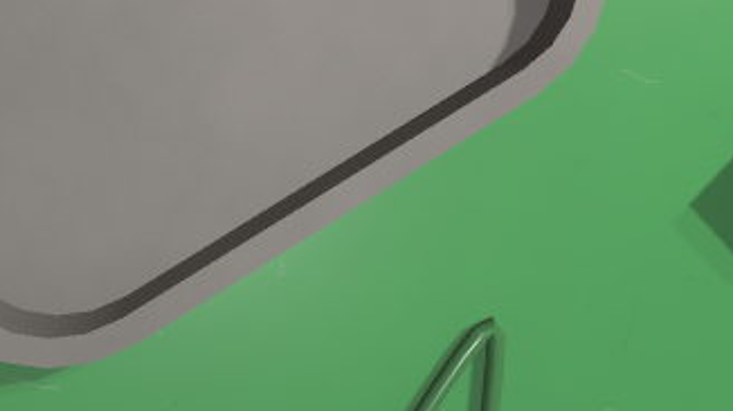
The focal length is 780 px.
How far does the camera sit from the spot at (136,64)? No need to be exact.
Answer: Its depth is about 19 centimeters.
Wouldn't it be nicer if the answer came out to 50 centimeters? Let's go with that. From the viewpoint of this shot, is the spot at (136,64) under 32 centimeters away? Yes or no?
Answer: yes
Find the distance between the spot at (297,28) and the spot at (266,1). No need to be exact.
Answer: Approximately 1 centimeter.
